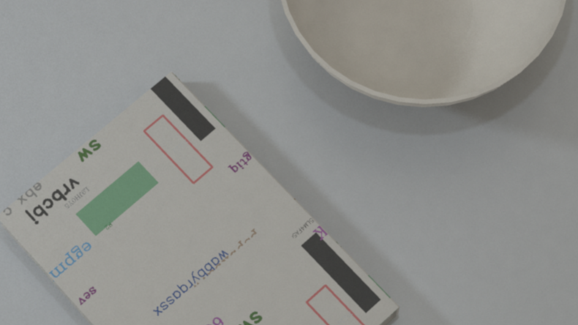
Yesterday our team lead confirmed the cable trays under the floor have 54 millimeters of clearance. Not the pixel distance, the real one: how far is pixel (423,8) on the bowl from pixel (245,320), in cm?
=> 24.8 centimetres or so.
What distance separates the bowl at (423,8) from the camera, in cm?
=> Estimated at 109.5 centimetres.
